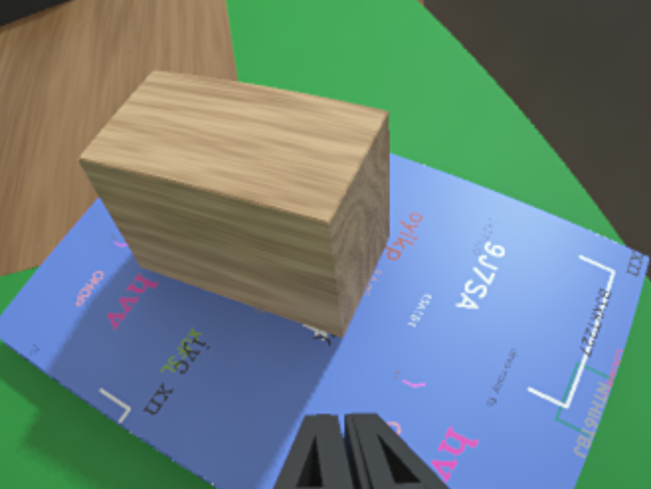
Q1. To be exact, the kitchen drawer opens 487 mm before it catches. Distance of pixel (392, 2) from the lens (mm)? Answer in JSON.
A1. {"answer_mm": 292}

